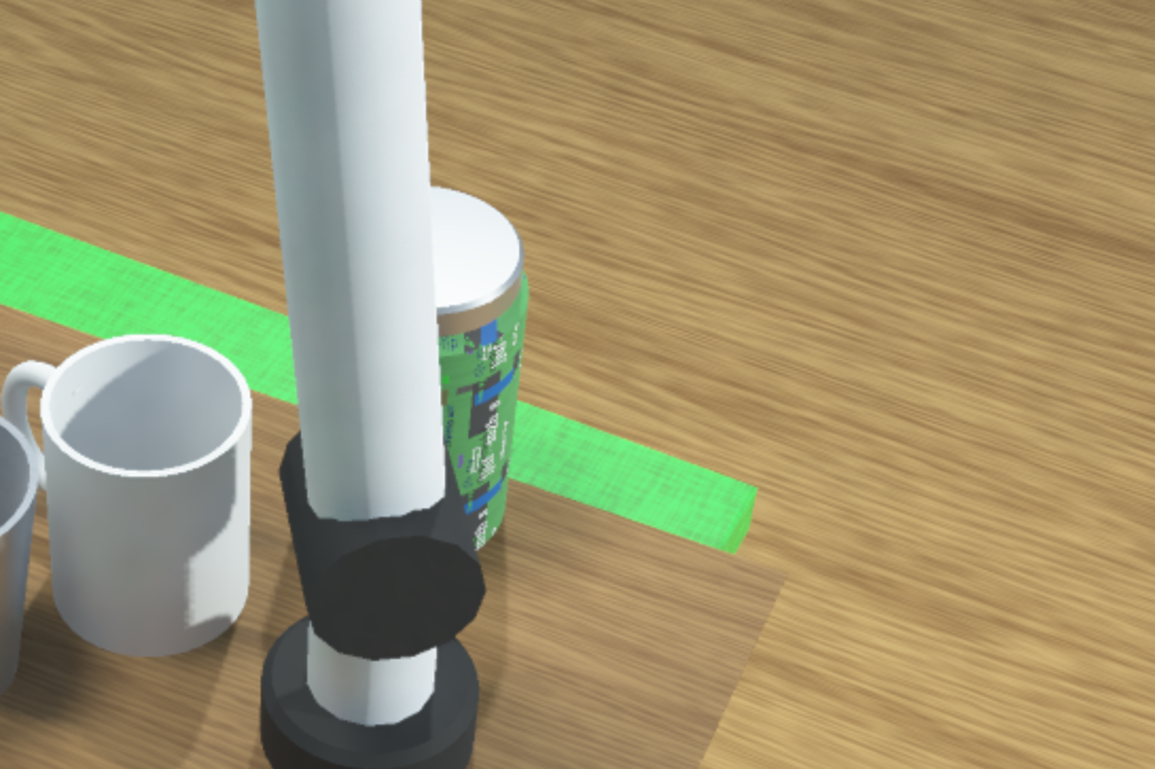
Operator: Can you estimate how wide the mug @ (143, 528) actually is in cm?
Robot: It measures about 7.9 cm.
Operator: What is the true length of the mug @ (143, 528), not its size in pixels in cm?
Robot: 12.4 cm end to end.
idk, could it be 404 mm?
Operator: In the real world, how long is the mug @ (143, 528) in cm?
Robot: Approximately 12.4 cm.
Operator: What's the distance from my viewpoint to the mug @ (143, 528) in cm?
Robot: Somewhere near 91.5 cm.
